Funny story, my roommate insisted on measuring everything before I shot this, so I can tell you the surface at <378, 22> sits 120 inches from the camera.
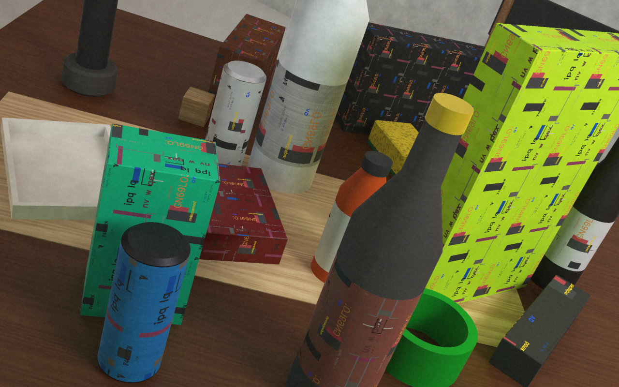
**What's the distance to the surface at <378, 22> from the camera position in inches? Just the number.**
120

